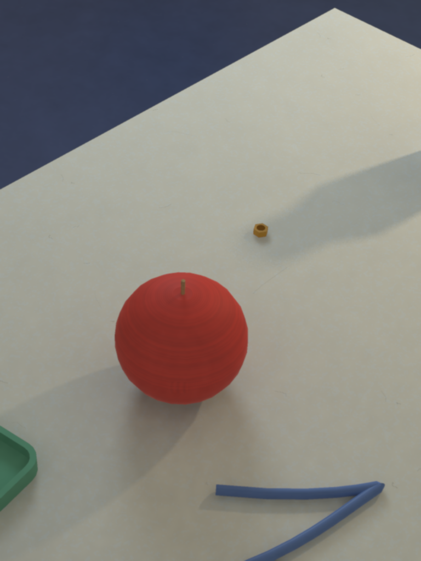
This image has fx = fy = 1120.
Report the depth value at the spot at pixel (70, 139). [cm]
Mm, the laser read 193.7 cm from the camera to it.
193.7 cm
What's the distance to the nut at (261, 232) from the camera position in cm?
around 80.4 cm
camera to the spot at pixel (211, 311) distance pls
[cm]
around 65 cm
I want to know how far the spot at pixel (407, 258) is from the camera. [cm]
around 79.7 cm
